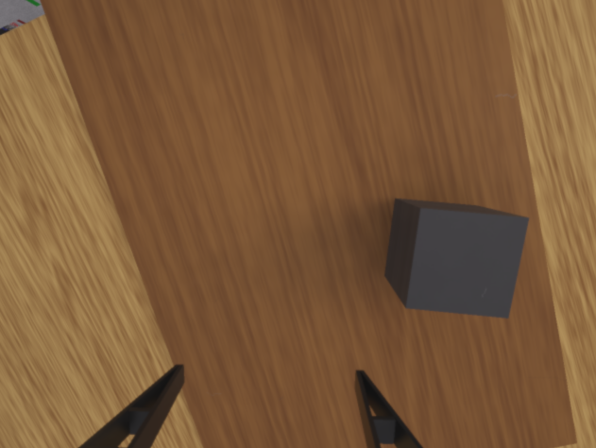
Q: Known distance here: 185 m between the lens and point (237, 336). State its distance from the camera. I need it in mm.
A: It looks closer to 185 millimetres, so I'd double-check that 185 m.
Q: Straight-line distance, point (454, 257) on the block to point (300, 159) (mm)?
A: 83 millimetres.
